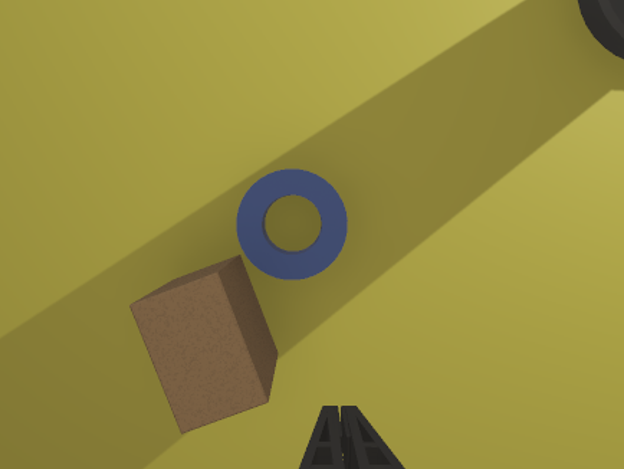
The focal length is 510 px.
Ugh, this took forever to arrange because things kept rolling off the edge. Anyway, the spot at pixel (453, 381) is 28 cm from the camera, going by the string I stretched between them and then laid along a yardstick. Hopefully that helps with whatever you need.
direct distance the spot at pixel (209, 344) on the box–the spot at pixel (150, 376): 9.2 cm
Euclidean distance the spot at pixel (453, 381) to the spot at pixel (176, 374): 15.3 cm
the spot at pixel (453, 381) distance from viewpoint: 28 cm
